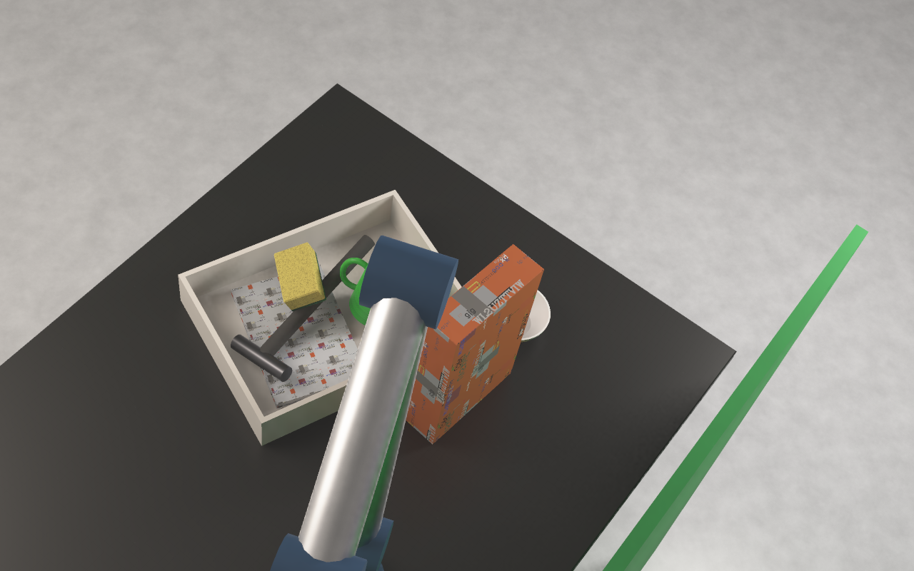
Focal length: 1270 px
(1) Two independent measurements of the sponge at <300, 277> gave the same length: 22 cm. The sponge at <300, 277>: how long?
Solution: From what you told me, 22 cm.
